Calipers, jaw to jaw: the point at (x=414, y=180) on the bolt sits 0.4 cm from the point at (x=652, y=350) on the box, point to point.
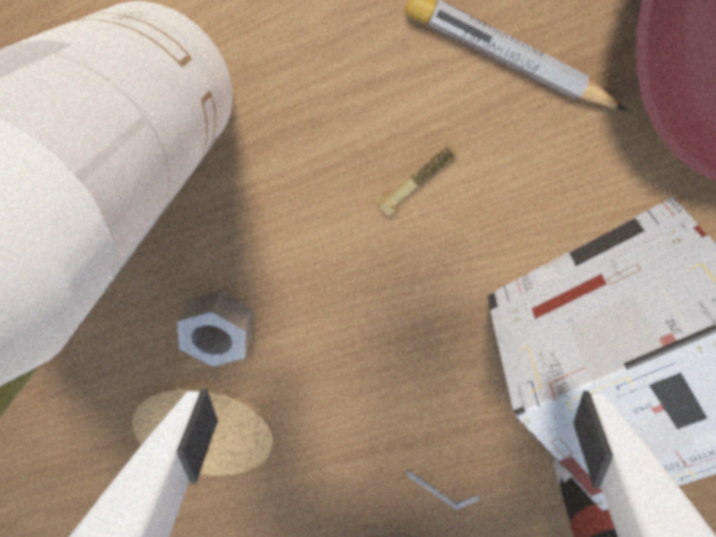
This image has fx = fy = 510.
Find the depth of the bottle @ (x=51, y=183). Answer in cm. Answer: 10.2 cm.
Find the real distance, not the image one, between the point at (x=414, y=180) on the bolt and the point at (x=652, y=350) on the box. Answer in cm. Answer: I think there's been a mix-up: it looks like 10.9 cm, not 0.4 cm.
